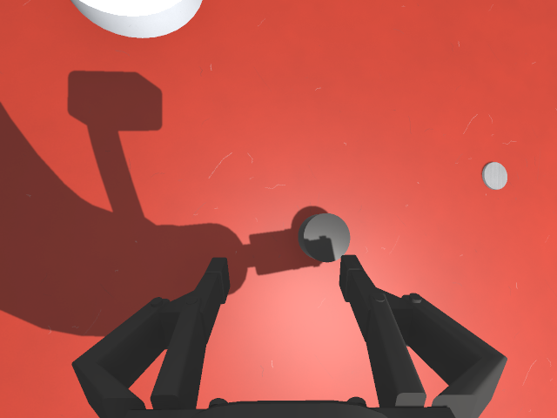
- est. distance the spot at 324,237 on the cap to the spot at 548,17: 298 mm
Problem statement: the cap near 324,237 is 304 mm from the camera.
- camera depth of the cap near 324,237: 304 mm
